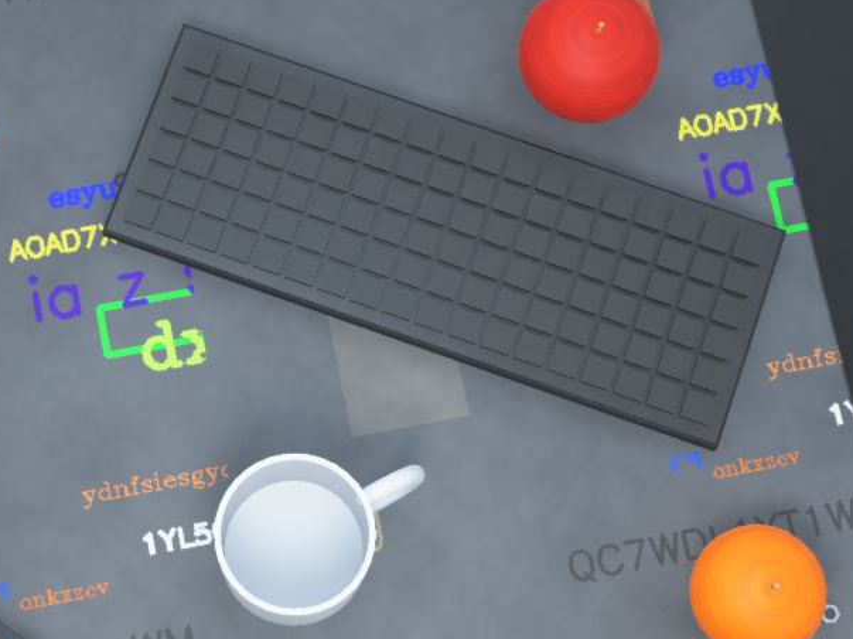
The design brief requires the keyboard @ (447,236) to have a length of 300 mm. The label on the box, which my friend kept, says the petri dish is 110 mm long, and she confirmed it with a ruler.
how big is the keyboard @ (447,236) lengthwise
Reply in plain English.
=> It's about 356 mm long.
